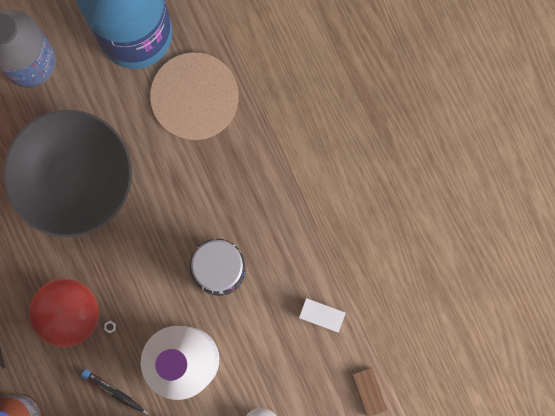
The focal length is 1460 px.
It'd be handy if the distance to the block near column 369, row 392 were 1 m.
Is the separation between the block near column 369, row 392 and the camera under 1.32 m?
No
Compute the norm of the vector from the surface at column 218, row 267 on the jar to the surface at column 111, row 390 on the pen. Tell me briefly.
About 0.21 m, straight-line.
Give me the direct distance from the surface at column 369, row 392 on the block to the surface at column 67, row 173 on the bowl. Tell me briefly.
My estimate is 0.43 m.
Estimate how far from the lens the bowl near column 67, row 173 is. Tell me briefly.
Around 1.7 m.
